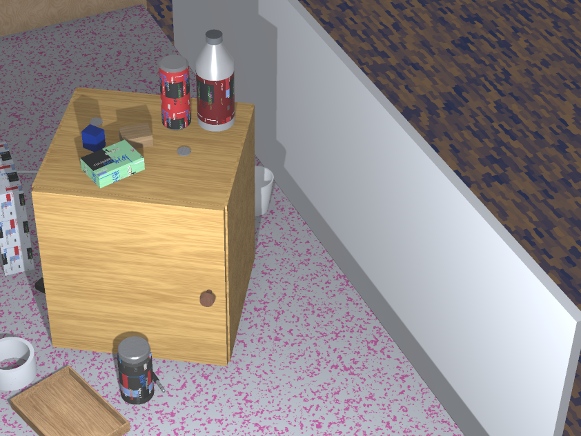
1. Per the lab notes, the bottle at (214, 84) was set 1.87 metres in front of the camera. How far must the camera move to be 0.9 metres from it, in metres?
0.97 metres
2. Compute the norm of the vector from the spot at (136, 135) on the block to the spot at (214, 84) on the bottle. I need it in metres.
~0.13 metres
